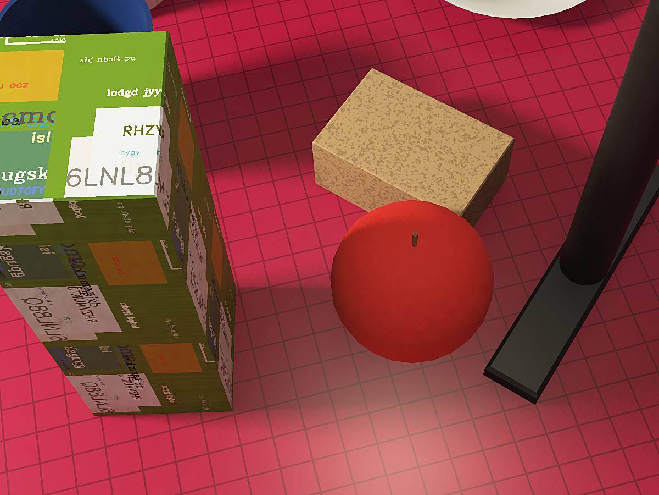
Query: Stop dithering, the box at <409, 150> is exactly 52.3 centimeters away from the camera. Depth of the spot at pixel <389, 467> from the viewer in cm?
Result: 48.4 centimeters
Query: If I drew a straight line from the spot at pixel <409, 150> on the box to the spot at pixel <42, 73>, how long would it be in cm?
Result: 22.7 centimeters
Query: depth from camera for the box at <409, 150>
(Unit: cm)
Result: 52.3 centimeters
